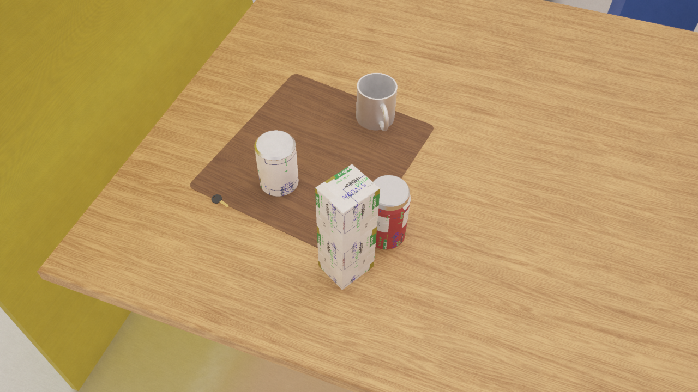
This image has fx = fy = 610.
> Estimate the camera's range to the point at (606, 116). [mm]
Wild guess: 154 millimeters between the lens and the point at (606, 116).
1318
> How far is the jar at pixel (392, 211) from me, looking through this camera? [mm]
1007
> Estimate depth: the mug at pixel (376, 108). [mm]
1233
